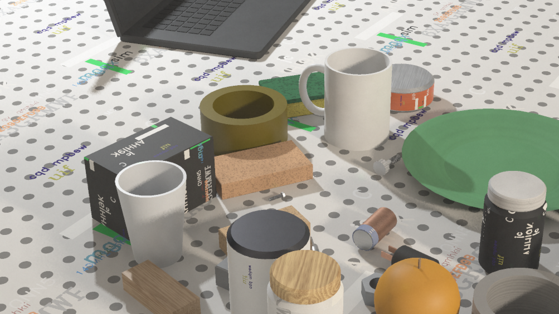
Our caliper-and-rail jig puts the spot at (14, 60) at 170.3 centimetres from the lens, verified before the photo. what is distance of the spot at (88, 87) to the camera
161.2 centimetres
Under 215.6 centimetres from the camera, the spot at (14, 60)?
Yep
